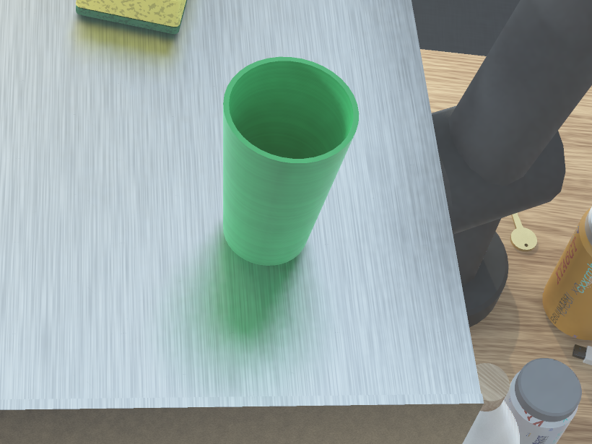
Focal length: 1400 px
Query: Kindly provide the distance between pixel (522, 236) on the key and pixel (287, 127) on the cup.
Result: 68.5 cm.
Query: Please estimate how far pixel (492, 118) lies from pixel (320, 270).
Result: 35.1 cm.
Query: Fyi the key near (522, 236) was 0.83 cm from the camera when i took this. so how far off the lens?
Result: It looks closer to 144 cm, so I'd double-check that 0.83 cm.
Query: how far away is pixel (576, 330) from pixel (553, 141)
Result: 23.3 cm.
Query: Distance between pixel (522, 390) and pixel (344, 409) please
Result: 46.5 cm.
